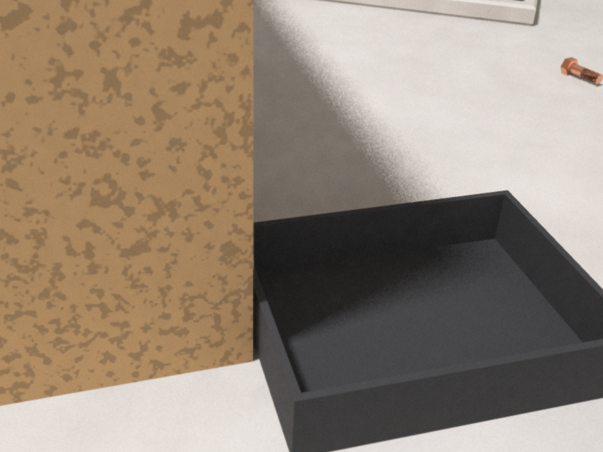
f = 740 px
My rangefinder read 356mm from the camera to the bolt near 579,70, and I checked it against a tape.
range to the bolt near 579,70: 356mm.
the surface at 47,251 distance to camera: 159mm.
